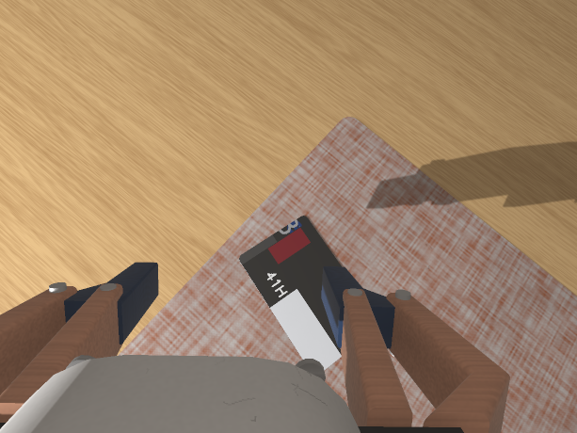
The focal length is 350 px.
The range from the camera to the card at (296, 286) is 22.5 centimeters.
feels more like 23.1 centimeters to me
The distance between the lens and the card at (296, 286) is 22.5 centimeters.
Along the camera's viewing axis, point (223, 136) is 24.7 centimeters out.
